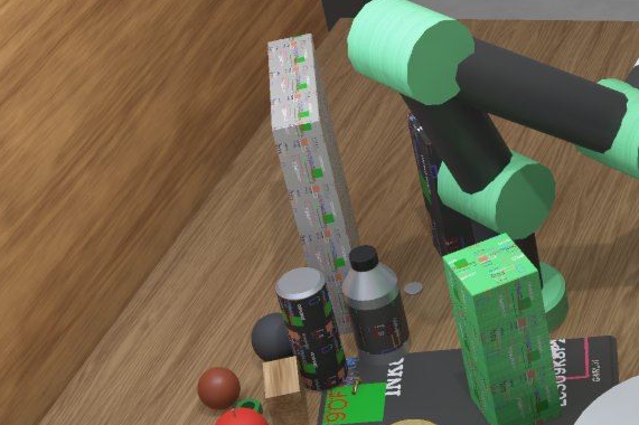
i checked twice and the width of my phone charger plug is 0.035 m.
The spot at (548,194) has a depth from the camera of 1.7 m.
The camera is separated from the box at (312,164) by 1.7 m.
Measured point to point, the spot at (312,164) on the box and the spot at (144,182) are 0.4 m apart.
